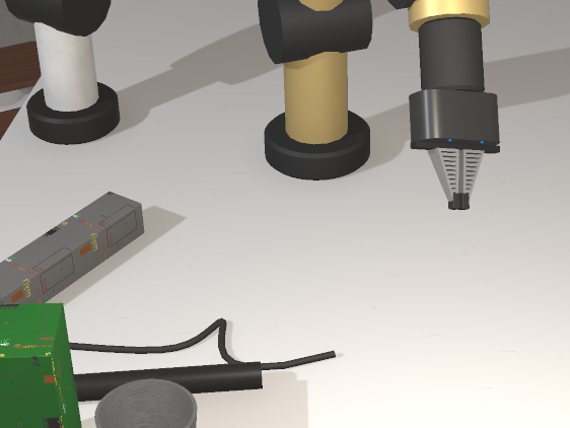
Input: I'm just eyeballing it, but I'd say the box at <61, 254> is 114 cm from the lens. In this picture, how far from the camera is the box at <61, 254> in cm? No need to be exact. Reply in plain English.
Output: The camera sees the box at <61, 254> at a depth of 136 cm.
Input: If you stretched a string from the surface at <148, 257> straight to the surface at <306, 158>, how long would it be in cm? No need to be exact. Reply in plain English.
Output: Straight-line distance, the surface at <148, 257> to the surface at <306, 158>: 22 cm.
